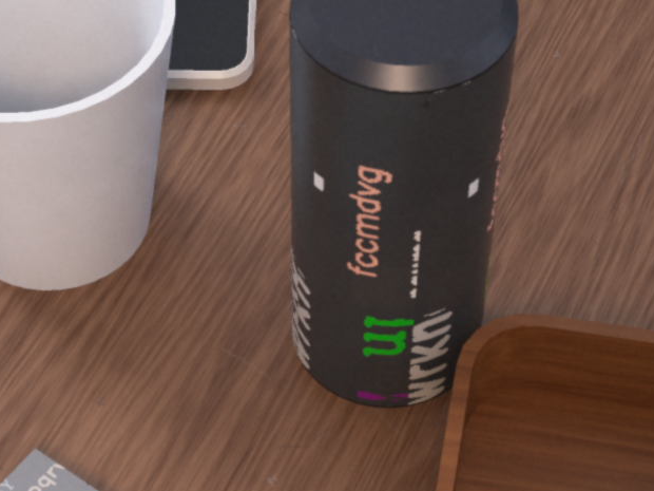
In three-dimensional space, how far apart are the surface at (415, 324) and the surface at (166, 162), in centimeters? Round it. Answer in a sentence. In the real scene, the surface at (415, 324) and the surface at (166, 162) are separated by 12 centimeters, point to point.
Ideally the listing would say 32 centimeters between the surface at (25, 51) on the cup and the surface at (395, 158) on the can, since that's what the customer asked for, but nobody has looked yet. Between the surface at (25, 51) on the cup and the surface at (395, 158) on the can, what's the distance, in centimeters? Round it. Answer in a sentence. The straight-line distance between the surface at (25, 51) on the cup and the surface at (395, 158) on the can is 16 centimeters.
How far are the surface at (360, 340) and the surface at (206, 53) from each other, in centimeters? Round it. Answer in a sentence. In the real scene, the surface at (360, 340) and the surface at (206, 53) are separated by 14 centimeters, point to point.
